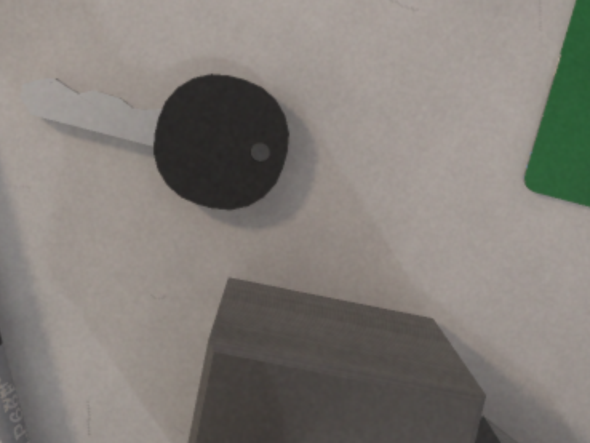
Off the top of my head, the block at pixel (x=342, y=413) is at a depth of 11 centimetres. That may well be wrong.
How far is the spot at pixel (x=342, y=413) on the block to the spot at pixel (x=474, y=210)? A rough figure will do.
About 6 centimetres
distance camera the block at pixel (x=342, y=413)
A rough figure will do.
About 12 centimetres
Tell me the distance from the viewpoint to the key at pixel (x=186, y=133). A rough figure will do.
About 15 centimetres
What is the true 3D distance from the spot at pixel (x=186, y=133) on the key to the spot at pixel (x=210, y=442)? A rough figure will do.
About 6 centimetres
